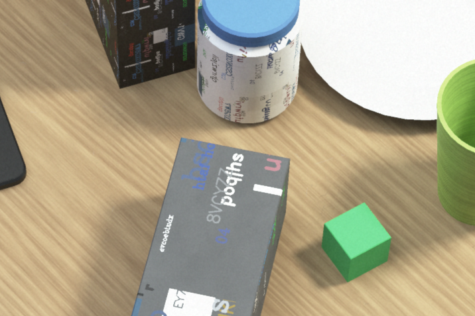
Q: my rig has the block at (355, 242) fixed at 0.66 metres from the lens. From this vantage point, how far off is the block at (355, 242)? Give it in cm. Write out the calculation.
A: Depth = 66.0 cm, as given
There's nothing to calculate: the depth is 66.0 cm.
